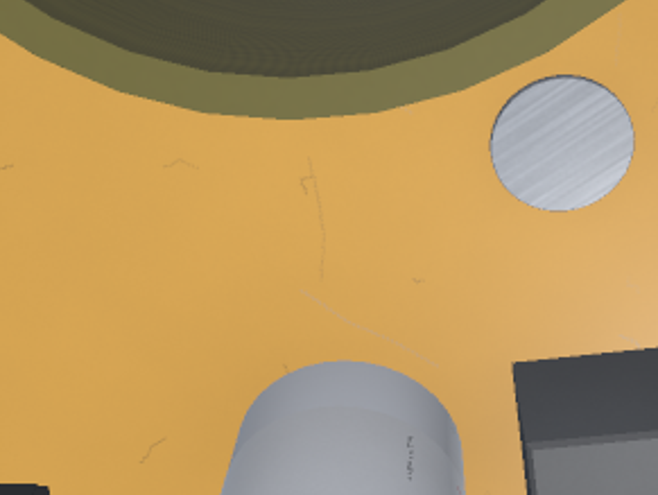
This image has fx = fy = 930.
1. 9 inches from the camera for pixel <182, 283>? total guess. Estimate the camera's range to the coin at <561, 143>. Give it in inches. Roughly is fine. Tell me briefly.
The scene depth at the coin at <561, 143> is 6 inches.
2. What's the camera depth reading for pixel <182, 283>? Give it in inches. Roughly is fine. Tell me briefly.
In camera coordinates, pixel <182, 283> has a depth of 7 inches.
